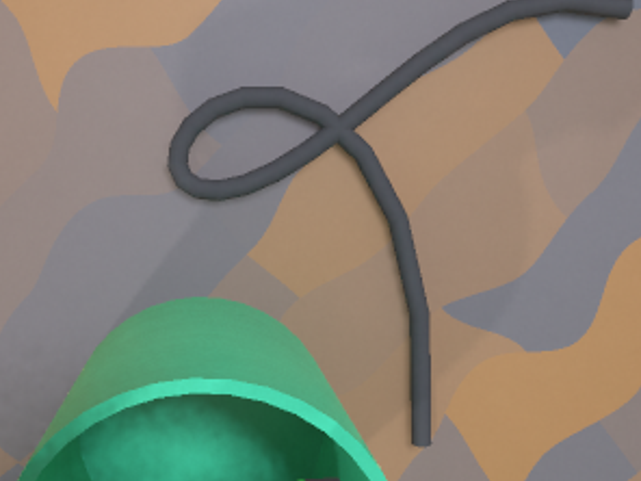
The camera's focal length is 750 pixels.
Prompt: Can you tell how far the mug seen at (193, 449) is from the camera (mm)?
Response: 234

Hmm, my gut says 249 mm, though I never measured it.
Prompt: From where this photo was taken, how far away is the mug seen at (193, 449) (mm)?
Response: 234

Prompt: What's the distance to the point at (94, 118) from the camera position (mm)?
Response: 224

